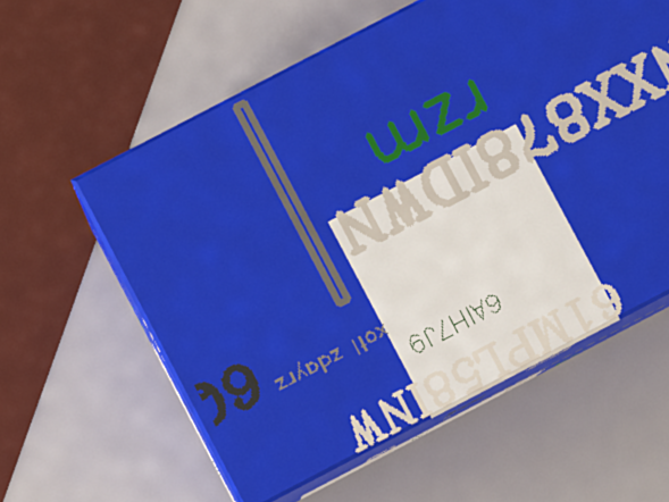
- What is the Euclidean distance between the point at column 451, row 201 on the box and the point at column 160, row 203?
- 54 millimetres
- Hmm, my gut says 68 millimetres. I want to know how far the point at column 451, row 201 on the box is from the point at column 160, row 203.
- 54 millimetres
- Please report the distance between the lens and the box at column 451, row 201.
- 673 millimetres
